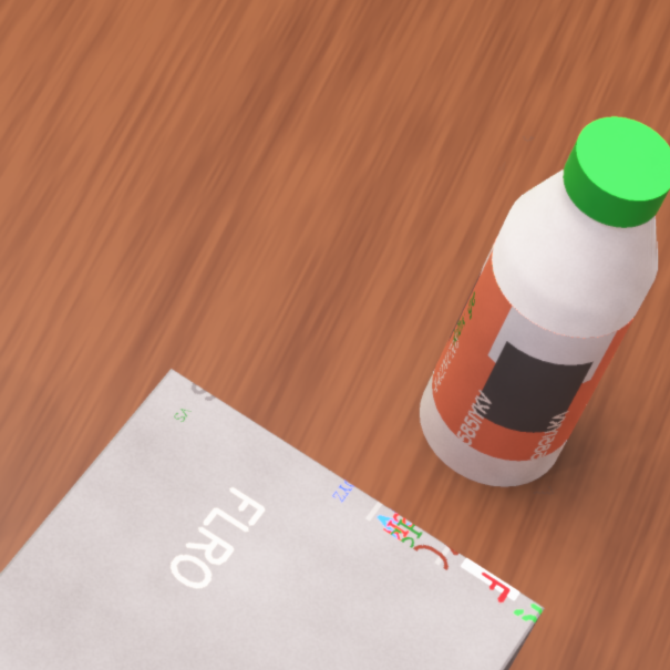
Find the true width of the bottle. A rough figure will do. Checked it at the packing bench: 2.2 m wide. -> About 0.05 m, going by the photo. Is 2.2 m a typo?
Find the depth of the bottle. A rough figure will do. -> ~0.94 m
